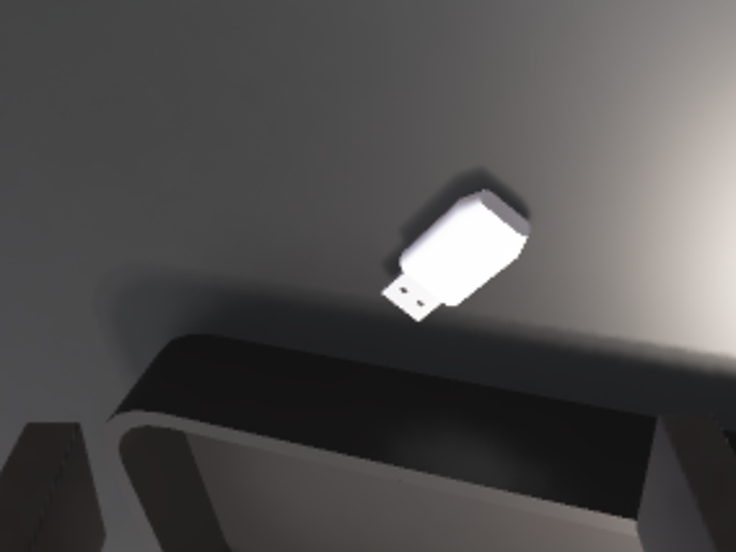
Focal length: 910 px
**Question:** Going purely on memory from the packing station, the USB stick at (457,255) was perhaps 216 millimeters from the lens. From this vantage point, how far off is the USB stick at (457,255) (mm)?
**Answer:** ~207 millimeters

